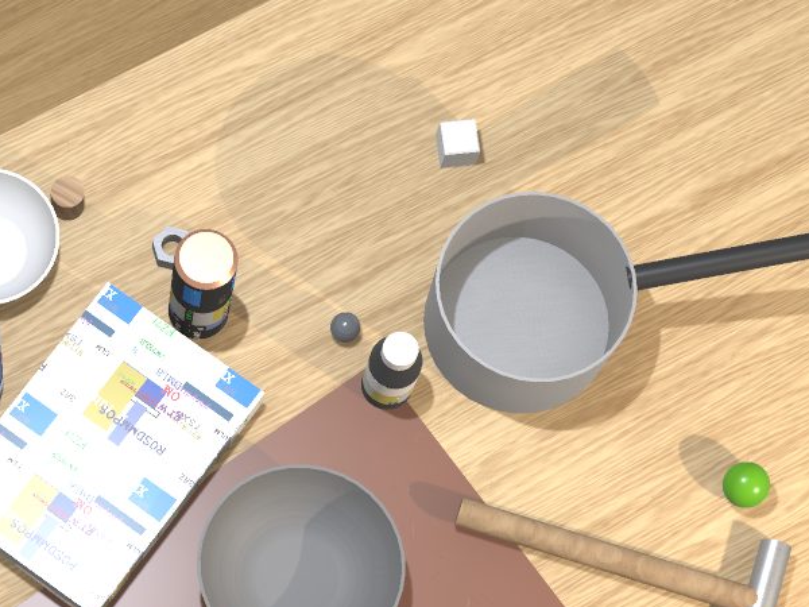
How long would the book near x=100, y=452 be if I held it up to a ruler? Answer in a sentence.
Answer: It's about 25 cm long.
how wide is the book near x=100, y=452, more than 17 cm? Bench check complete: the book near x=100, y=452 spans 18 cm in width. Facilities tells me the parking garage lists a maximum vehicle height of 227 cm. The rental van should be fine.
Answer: yes
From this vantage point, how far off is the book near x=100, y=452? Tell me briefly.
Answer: 242 cm.
